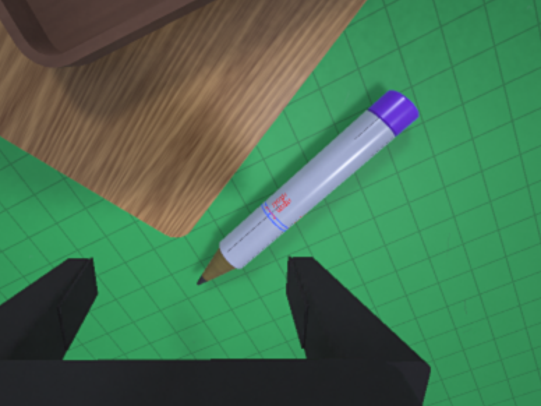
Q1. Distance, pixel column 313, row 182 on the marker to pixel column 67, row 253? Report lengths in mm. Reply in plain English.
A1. Around 129mm.

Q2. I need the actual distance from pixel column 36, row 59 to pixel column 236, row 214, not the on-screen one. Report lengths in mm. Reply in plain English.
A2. I'd say 106mm.

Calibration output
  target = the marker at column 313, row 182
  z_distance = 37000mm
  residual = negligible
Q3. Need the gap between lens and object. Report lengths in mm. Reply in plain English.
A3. That 37000mm doesn't fit this picture. I'd estimate 143mm.

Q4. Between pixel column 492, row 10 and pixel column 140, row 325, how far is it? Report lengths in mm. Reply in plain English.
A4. Approximately 224mm.

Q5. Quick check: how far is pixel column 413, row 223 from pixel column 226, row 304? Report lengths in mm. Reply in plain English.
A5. Around 106mm.

